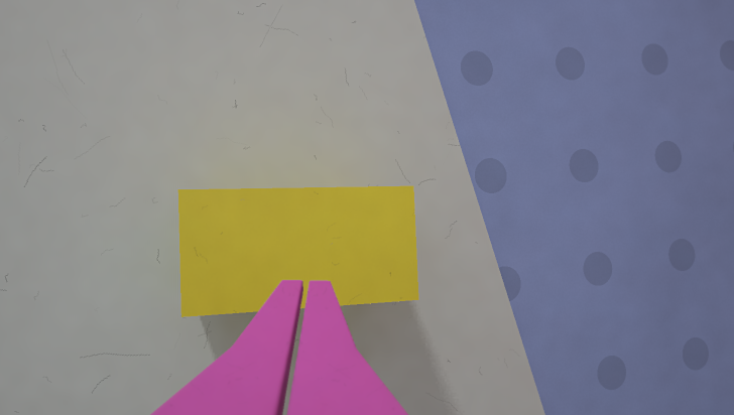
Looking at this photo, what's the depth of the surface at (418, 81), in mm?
~225mm.
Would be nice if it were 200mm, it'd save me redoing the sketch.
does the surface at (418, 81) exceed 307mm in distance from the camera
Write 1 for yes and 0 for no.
0
